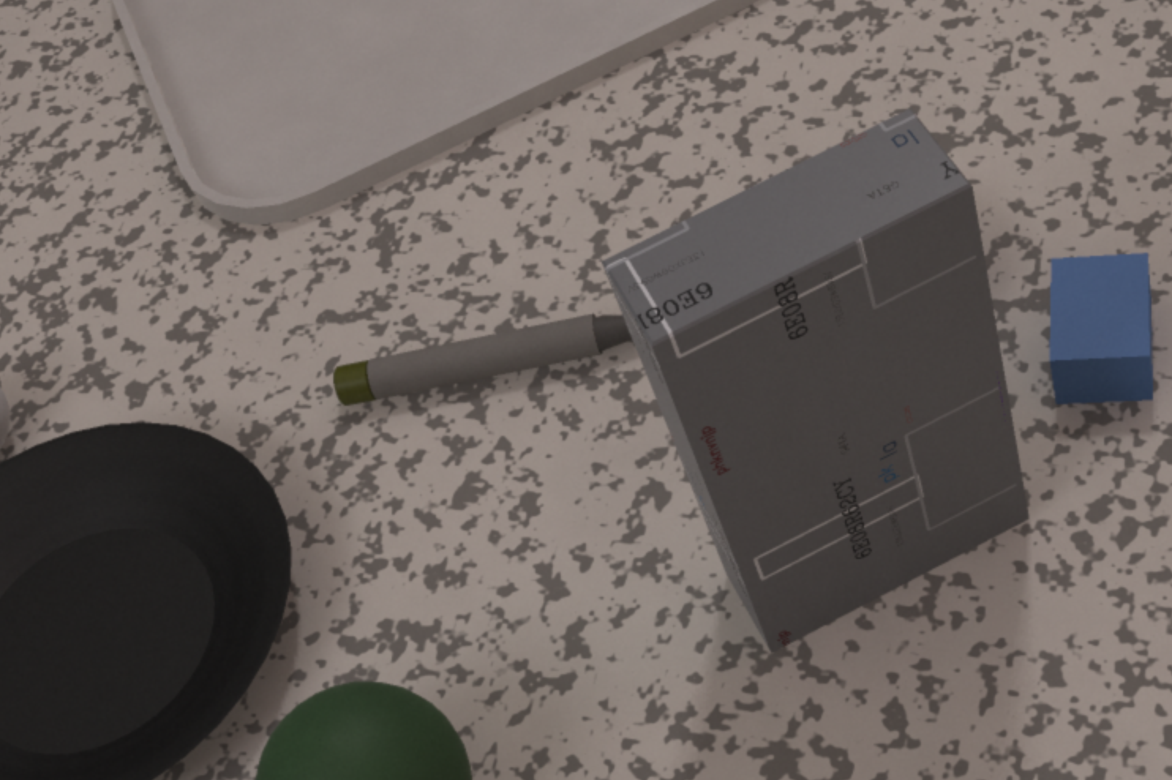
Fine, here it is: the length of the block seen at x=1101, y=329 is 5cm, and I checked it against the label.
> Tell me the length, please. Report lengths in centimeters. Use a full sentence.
The longest visible dimension of the block seen at x=1101, y=329 is 5 cm.
